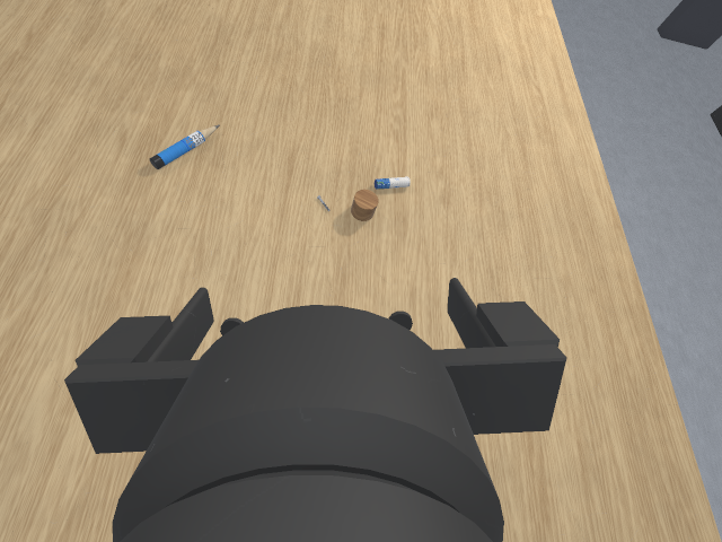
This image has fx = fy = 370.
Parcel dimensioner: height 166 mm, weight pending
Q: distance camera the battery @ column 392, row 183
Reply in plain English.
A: It's roughly 522 mm from the lens.
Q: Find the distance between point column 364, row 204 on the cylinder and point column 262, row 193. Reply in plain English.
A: They're about 136 mm apart.
